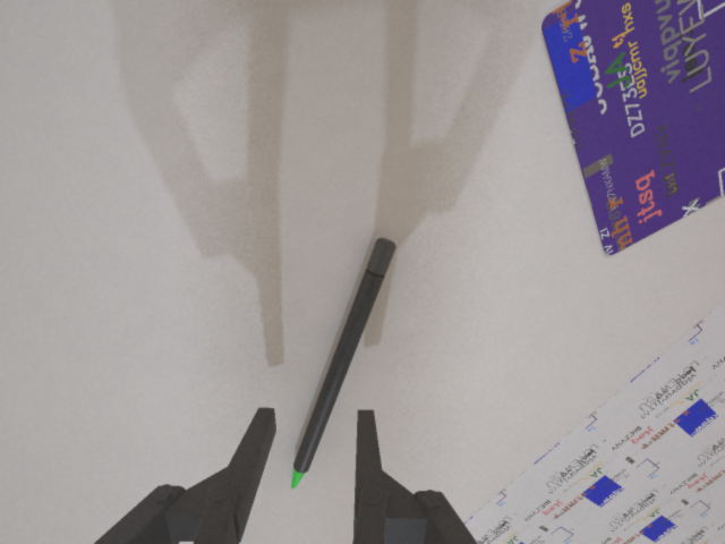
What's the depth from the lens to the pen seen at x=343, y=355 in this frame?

around 12.5 centimeters

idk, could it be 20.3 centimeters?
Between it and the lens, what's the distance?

around 12.5 centimeters

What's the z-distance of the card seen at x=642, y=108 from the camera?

around 11.2 centimeters

